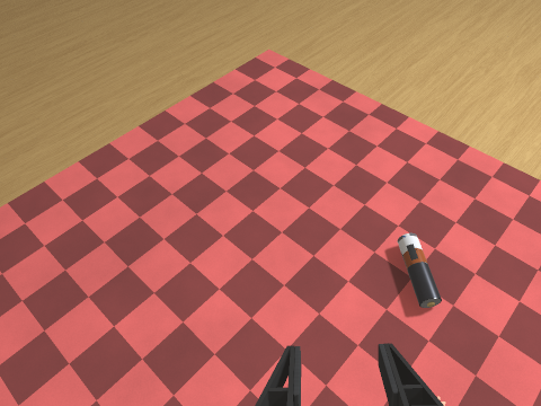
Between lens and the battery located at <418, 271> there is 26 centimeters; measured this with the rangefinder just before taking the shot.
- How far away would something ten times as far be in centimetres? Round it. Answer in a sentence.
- Going by the figure you gave, it's 260 centimeters.
